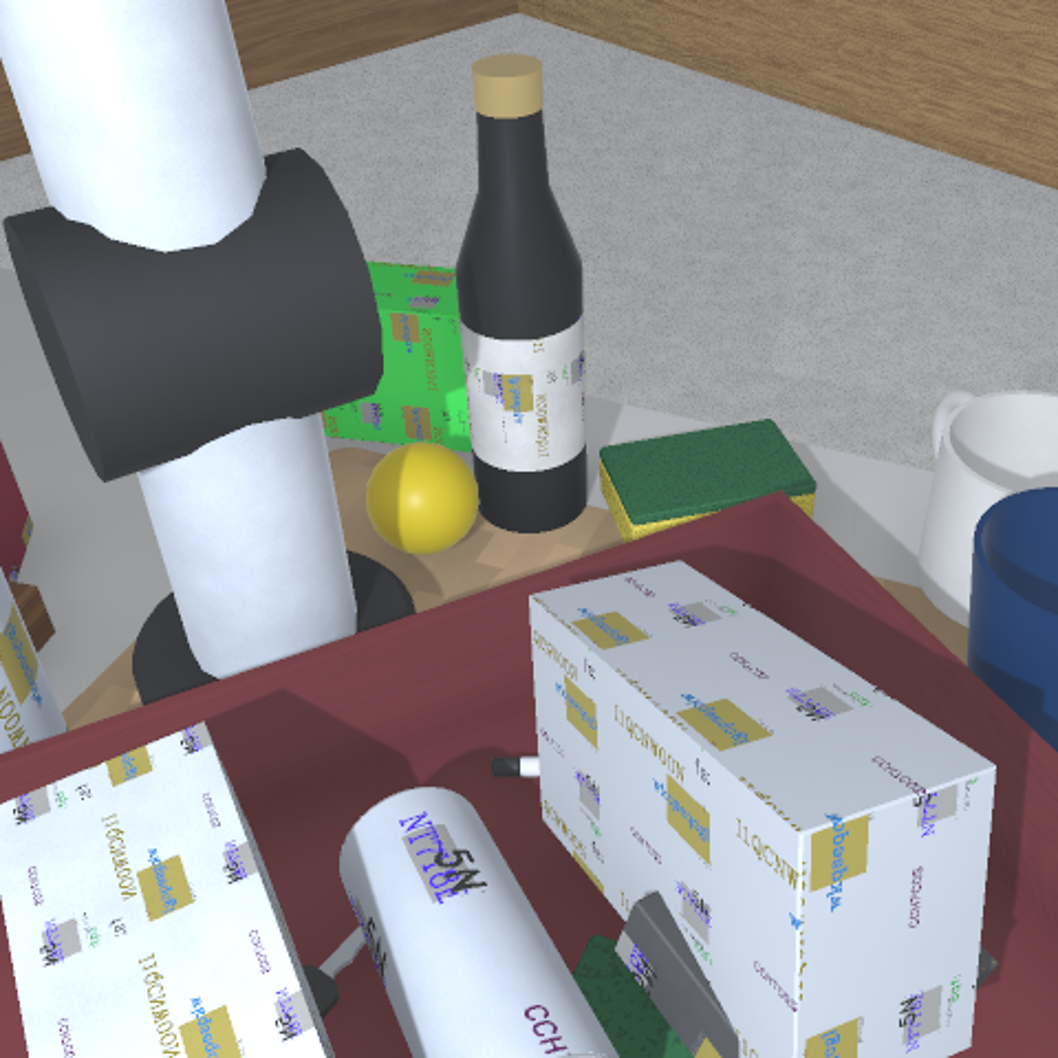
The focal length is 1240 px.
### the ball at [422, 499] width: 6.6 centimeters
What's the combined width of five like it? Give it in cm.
That would be 33 centimeters.

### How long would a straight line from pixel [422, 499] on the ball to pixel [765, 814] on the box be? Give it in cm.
It comes to 38.7 centimeters.

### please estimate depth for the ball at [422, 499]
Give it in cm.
The depth is 73.2 centimeters.

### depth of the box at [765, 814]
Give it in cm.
The depth is 39.1 centimeters.

